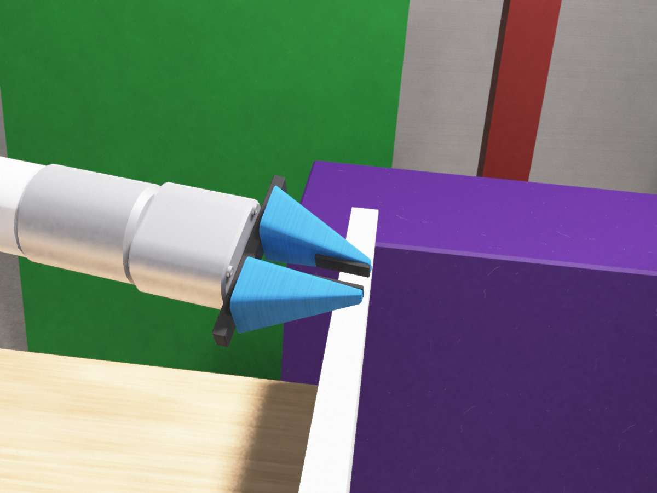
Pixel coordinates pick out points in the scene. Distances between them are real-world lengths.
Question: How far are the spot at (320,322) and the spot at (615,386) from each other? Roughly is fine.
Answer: 38 centimeters

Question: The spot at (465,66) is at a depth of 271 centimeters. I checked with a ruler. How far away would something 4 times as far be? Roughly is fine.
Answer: 1084 centimeters

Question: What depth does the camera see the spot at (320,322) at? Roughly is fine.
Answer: 106 centimeters

